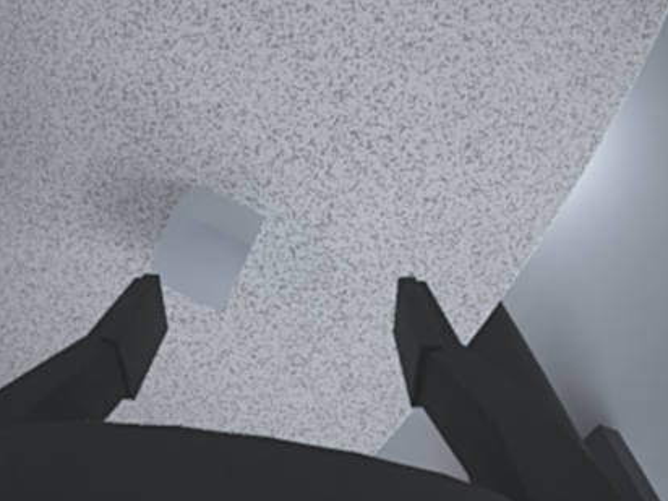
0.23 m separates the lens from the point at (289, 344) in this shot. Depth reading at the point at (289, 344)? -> 0.23 m
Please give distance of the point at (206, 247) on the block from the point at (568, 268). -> Roughly 1.445 m
